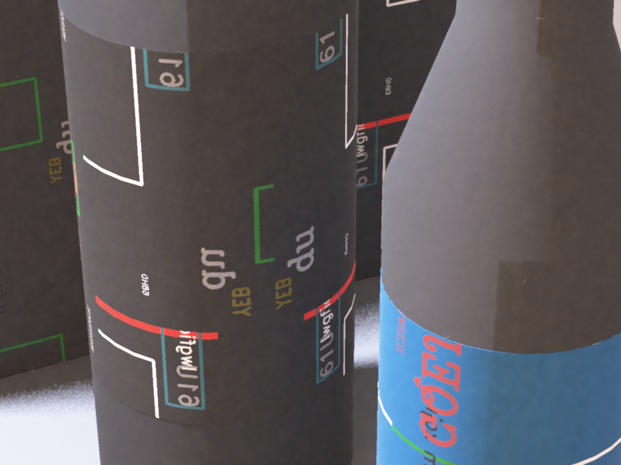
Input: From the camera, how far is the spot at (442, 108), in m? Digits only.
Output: 0.332
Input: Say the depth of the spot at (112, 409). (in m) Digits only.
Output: 0.456
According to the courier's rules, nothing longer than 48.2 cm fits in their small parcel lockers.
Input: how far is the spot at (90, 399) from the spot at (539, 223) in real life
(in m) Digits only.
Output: 0.229
